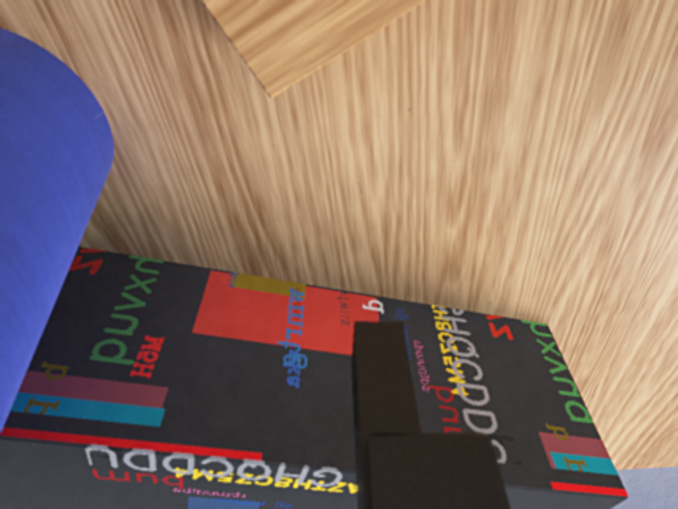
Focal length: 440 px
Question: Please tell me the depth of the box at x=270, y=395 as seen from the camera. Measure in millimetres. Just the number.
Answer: 154

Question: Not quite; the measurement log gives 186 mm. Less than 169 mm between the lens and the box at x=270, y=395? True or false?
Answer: false

